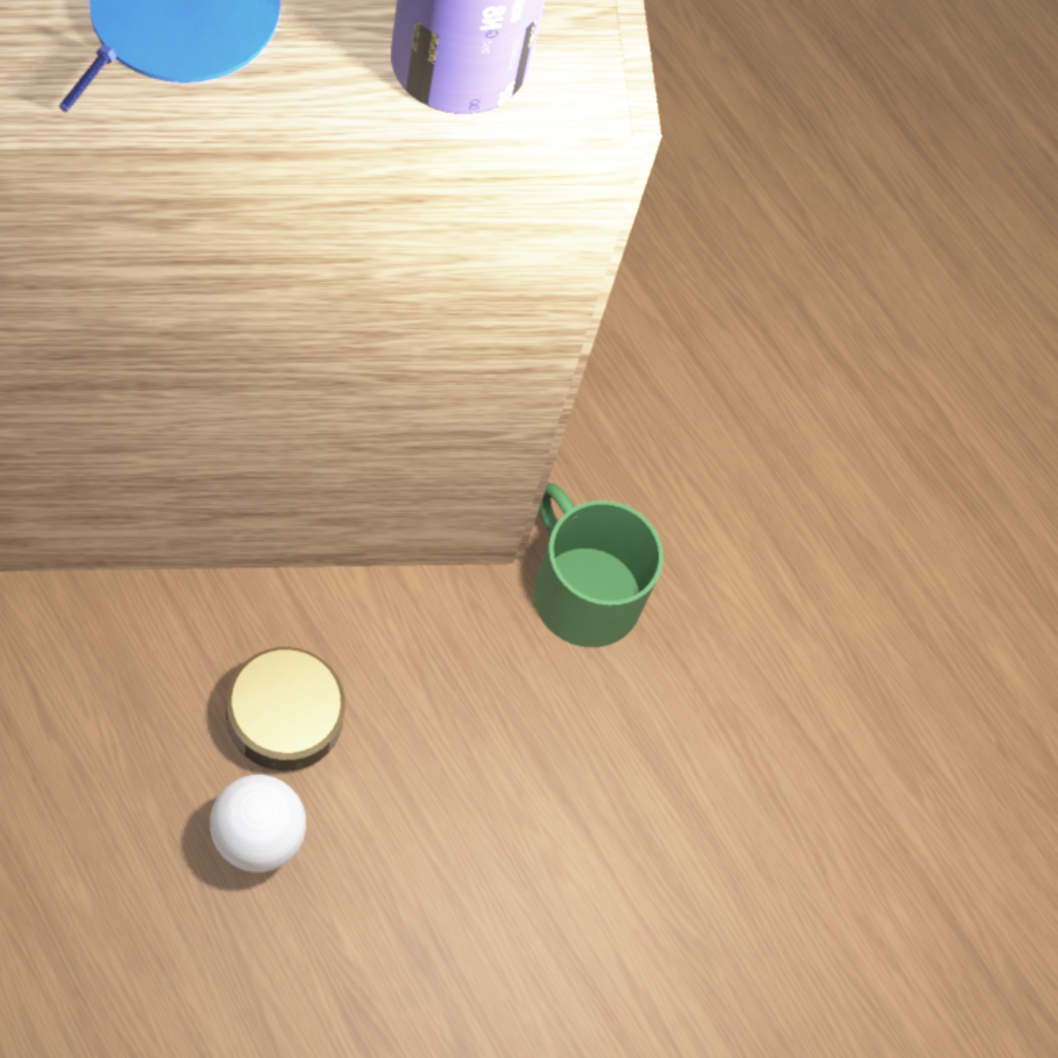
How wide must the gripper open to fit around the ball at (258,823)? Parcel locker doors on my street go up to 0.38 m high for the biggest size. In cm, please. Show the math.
Depth ~ 148.0 cm
Edge pixels: (224, 790), (291, 857)
Apparent size = sqrt((291 - 224)**2 + (857 - 790)**2) = 95 px
Focal length ~ 2160 px
Physical size = depth * apparent size / focal length = 148.0 * 95 / 2160 = 6.5 cm
